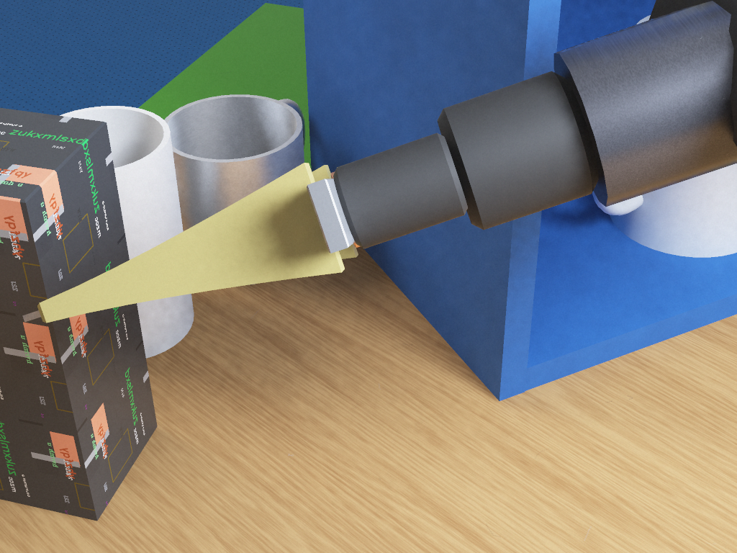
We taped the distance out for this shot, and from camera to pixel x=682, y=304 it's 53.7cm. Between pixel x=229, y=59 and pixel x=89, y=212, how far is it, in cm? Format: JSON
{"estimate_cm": 42}

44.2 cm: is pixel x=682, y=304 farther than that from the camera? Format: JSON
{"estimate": true}

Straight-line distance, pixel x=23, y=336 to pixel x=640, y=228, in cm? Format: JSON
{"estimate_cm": 32.1}

